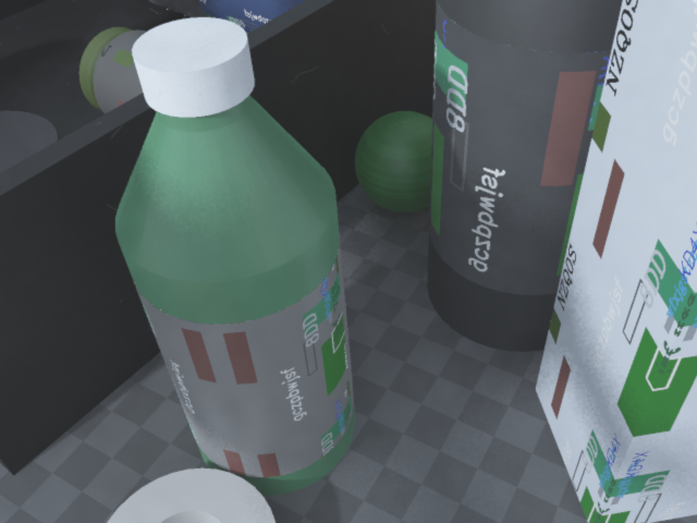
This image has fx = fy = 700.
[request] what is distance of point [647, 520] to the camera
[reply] The depth is 26.7cm.
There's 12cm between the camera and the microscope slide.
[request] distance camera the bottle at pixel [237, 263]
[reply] I'd say 19.9cm.
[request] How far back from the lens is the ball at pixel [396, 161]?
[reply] Roughly 36.9cm from the viewpoint.
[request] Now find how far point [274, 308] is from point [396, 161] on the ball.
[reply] About 17.6cm, straight-line.
